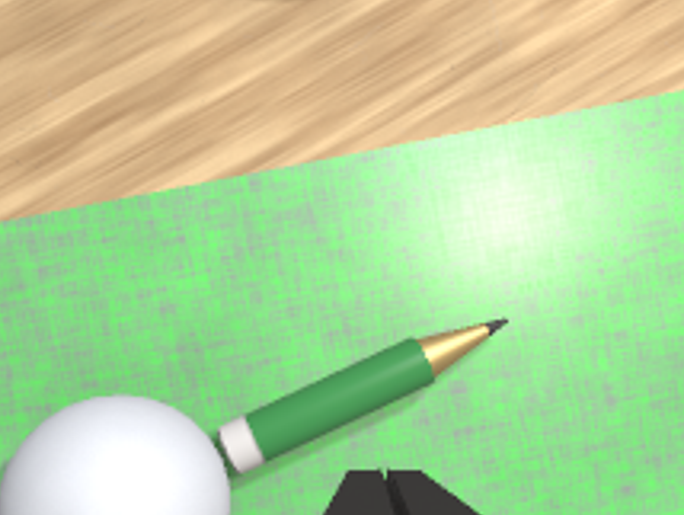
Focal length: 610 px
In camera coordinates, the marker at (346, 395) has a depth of 197mm.
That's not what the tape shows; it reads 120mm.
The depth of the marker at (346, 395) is 120mm.
